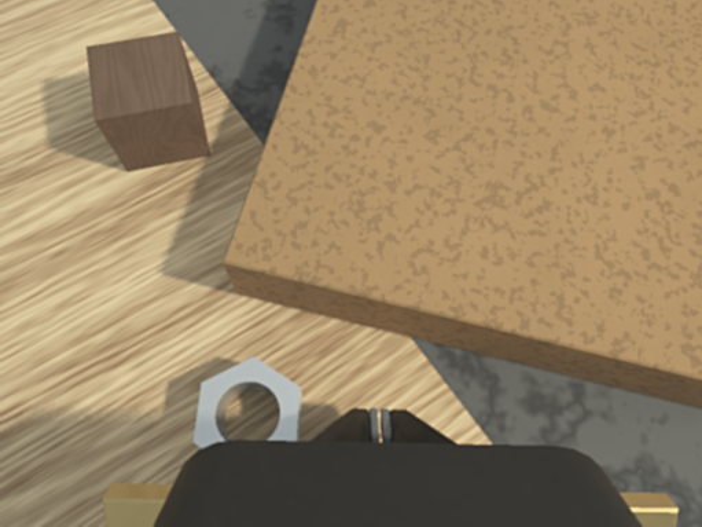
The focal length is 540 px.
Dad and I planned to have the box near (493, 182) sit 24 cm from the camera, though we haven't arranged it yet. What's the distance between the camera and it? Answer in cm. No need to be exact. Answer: Approximately 19 cm.
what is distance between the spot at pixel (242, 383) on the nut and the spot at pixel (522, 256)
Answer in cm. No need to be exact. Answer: Approximately 10 cm.
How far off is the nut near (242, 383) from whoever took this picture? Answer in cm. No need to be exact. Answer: Approximately 18 cm.
